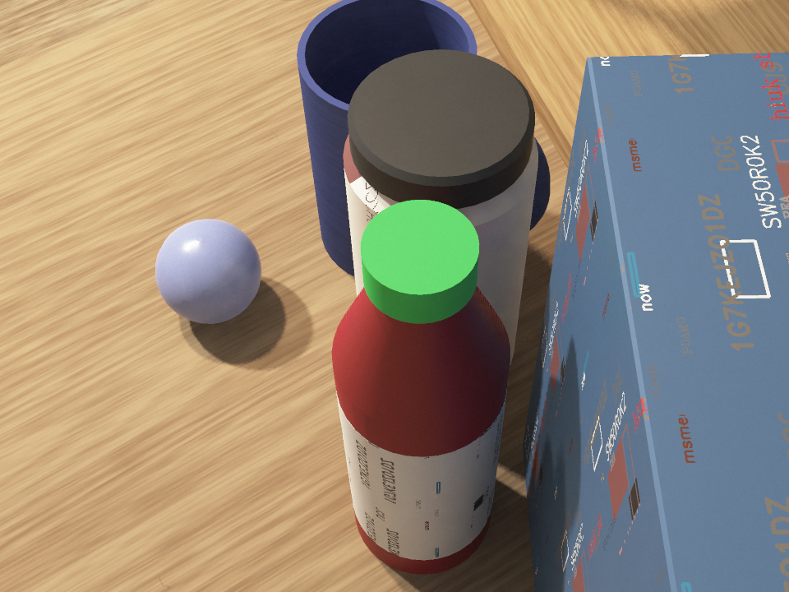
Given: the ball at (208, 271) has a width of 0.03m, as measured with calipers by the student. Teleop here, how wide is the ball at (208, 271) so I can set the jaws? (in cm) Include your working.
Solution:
Real span ~ 3.0 cm (your figure)
Answer: 3.0 cm
